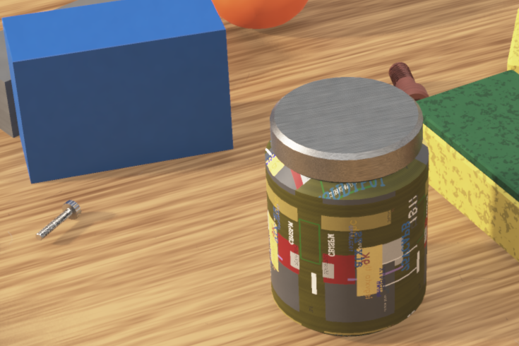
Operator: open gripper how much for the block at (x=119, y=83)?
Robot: ~10.9 centimeters
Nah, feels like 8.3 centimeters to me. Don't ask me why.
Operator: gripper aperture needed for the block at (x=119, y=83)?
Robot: ~10.9 centimeters
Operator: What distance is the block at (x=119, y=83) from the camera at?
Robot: ~79.1 centimeters
